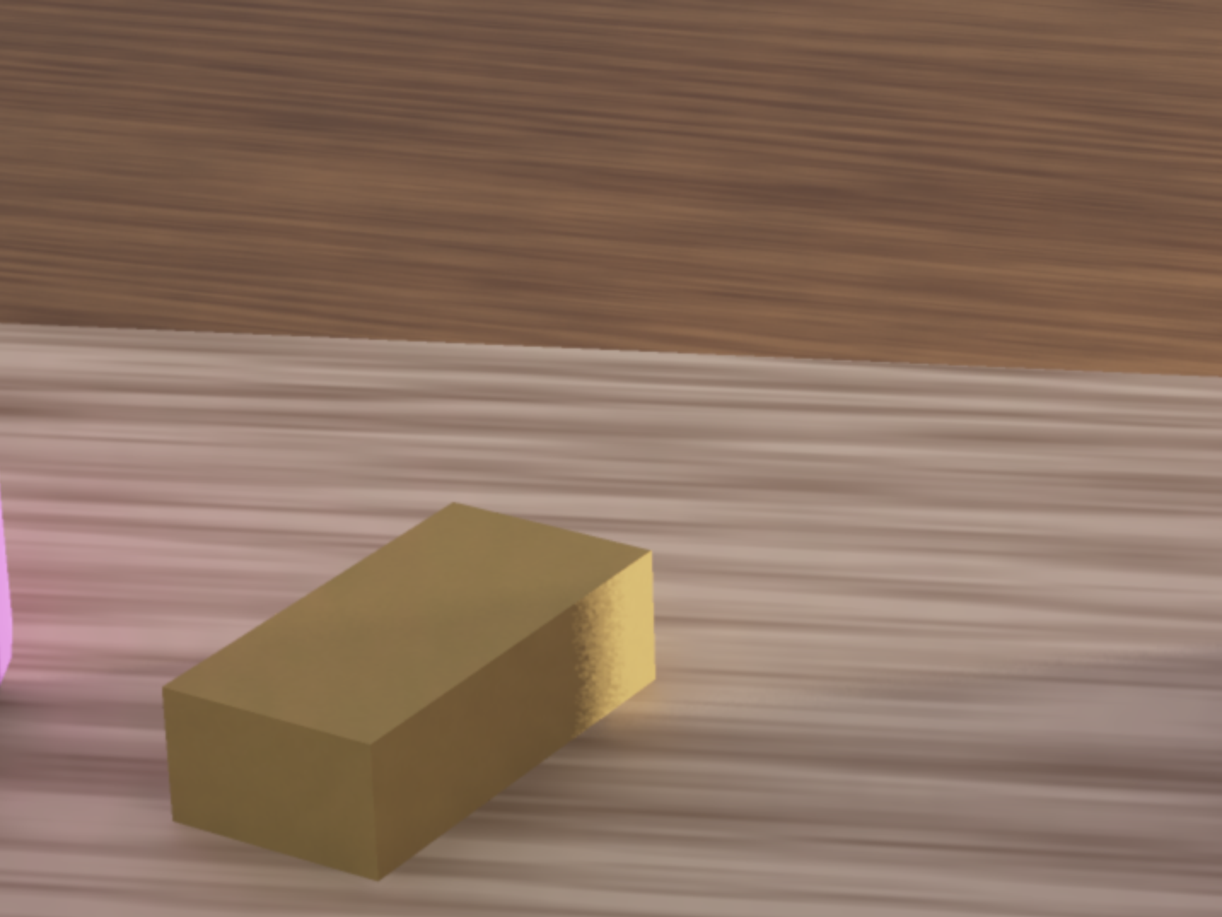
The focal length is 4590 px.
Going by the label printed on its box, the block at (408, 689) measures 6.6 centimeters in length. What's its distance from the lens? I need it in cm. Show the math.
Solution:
True span: about 6.6 cm (your figure)
Edge pixels: (199, 829), (639, 548)
Span in pixels = sqrt((639 - 199)^2 + (829 - 548)^2) = 522 px
Depth = focal length * true span / span in pixels = 4590 * 6.6 / 522 = 58.0 cm
